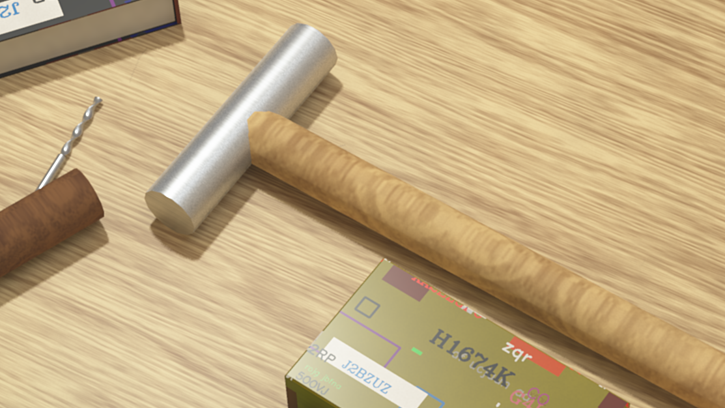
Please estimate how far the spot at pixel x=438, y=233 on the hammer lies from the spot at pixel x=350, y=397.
Close to 12 cm.
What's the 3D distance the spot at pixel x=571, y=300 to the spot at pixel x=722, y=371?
Roughly 7 cm in a straight line.
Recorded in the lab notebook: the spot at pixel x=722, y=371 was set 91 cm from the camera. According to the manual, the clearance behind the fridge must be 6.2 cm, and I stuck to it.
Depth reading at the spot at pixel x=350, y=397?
85 cm from the camera.
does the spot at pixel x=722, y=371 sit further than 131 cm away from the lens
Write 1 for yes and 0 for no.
0
